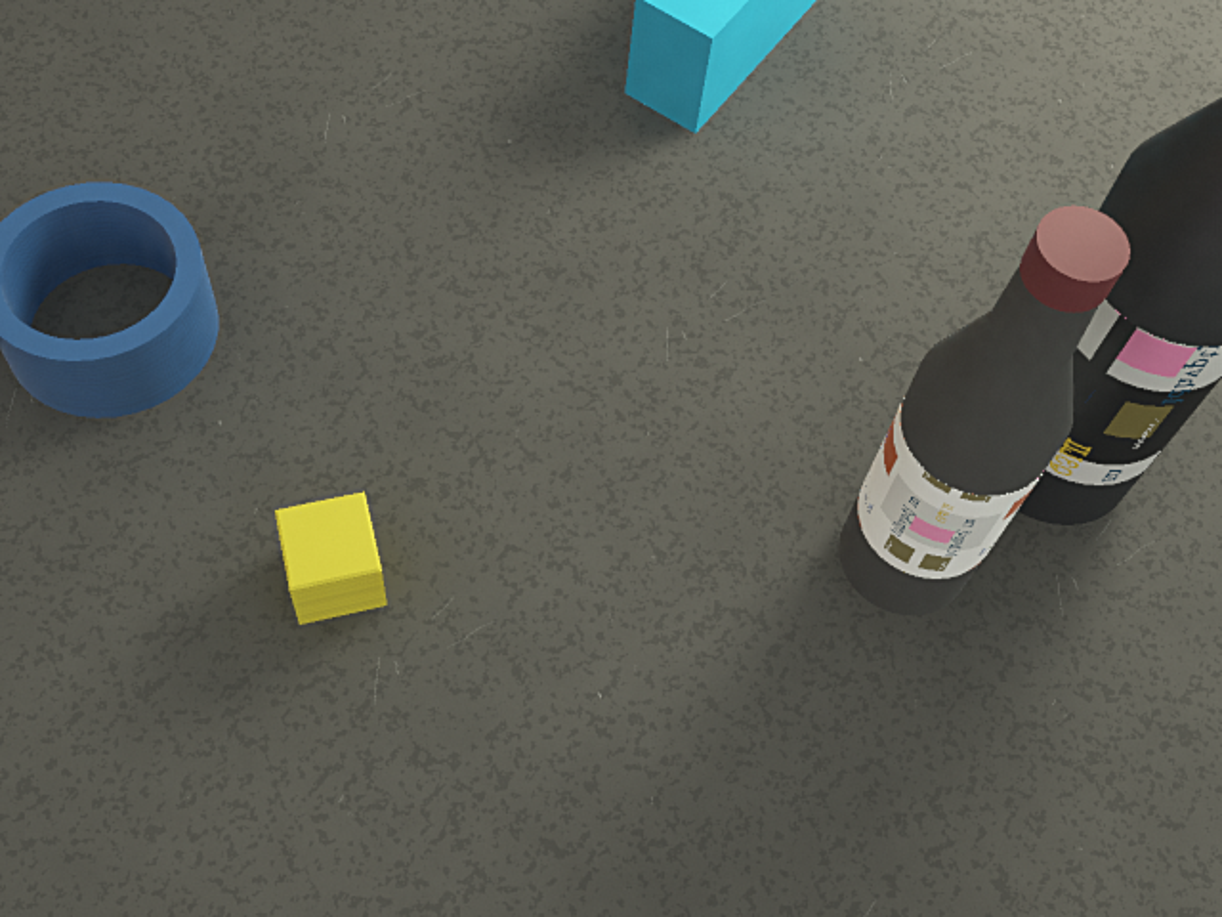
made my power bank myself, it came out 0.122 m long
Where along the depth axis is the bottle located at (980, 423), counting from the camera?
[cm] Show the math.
Physical span ≈ 5.8 cm
Opposite edges: (920, 362), (1054, 454)
Span in pixels = √((1054 - 920)² + (454 - 362)²) = 163 px
Focal length ≈ 1470 px
Distance = focal length × physical span / span in pixels = 1470 × 5.8 / 163 = 52.3 cm
